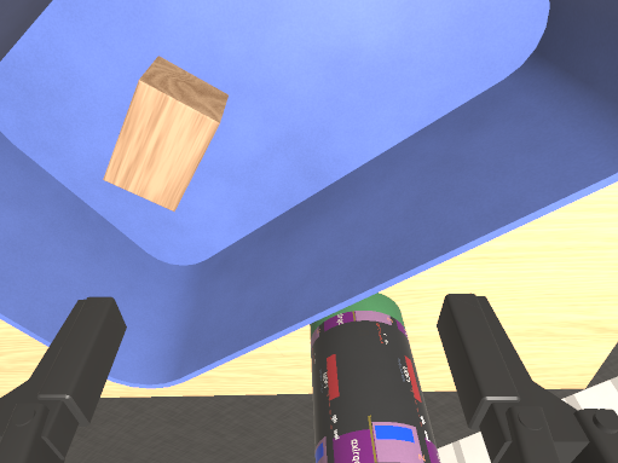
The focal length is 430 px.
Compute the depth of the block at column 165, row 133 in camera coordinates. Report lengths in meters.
About 0.144 m

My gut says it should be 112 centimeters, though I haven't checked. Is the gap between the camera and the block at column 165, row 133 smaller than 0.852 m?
Yes

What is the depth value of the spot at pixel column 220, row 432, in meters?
About 0.33 m

